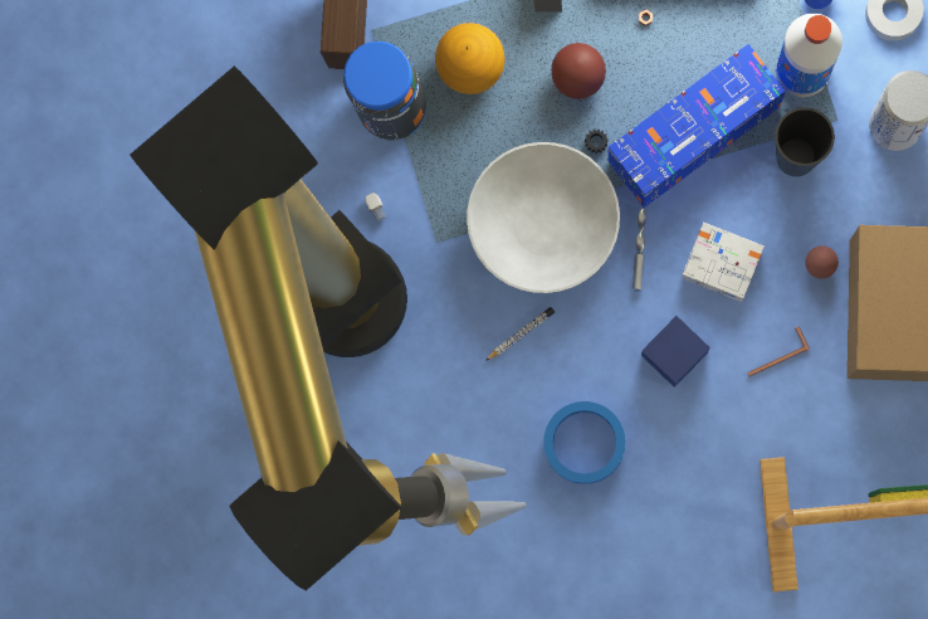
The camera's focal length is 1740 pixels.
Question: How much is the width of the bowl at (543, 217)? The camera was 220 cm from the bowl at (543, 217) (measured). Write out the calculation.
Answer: Distance ≈ 220.0 cm (as stated)
Endpoints: (467, 217), (619, 217)
Apparent size = 619 − 467 = 152 px
Actual size = distance × apparent size ÷ focal length = 220.0 × 152 ÷ 1740 = 19.2 cm
